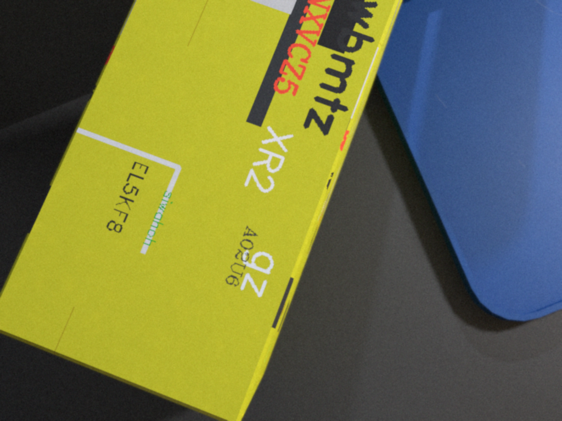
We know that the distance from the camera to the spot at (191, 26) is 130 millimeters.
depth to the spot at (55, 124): 306 millimeters.
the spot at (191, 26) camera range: 130 millimeters.
